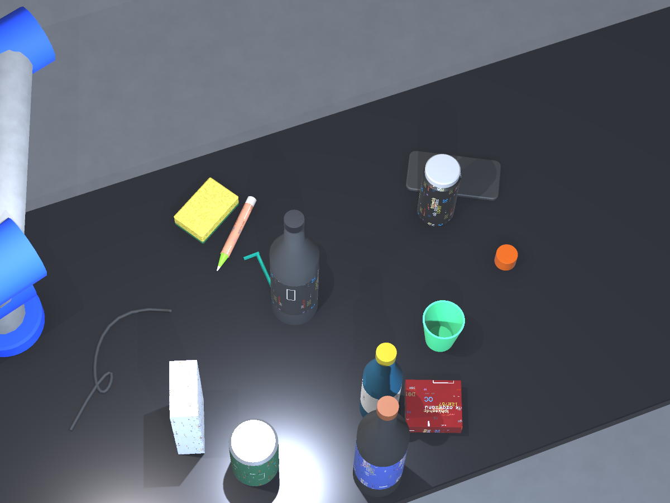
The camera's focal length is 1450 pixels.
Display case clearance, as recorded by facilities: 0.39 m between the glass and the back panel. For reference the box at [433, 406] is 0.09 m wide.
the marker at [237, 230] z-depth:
2.46 m
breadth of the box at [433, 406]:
0.09 m
